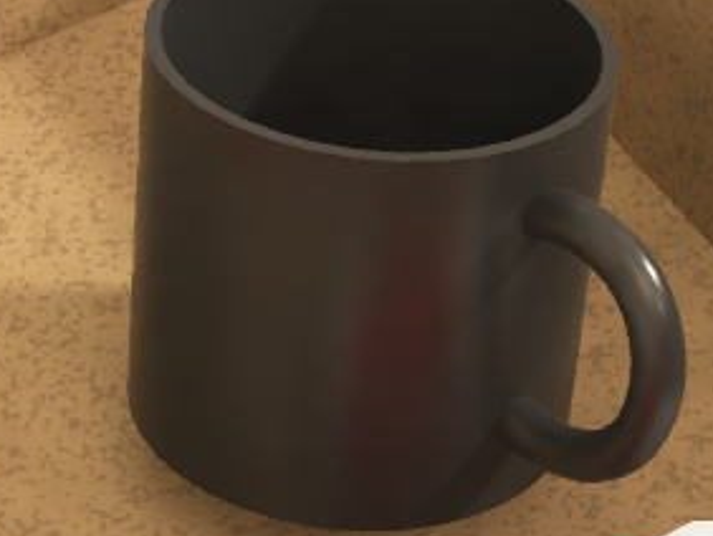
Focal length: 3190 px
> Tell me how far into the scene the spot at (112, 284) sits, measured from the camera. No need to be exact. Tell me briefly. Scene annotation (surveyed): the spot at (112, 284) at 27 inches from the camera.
The spot at (112, 284) has a depth from the camera of 27 inches.
